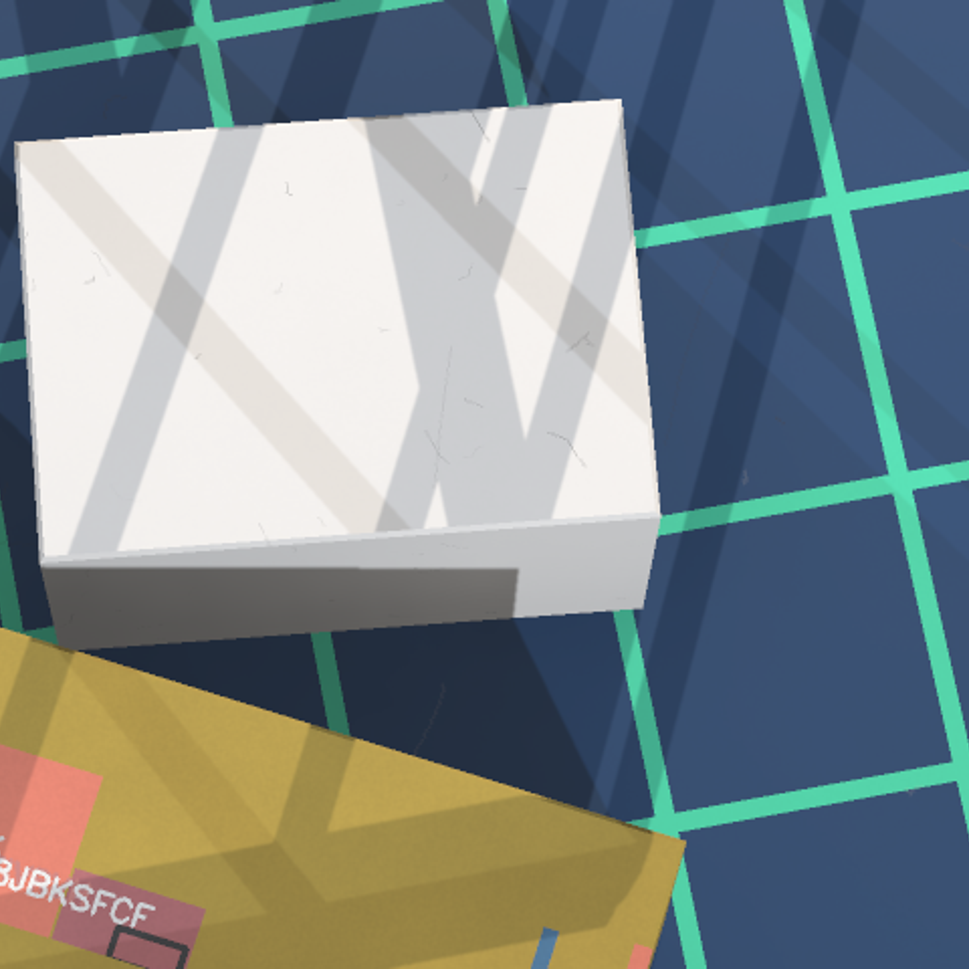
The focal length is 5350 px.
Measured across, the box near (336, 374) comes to 0.099 m.
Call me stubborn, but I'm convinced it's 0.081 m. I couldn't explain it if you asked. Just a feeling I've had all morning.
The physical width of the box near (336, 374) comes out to 0.099 m.
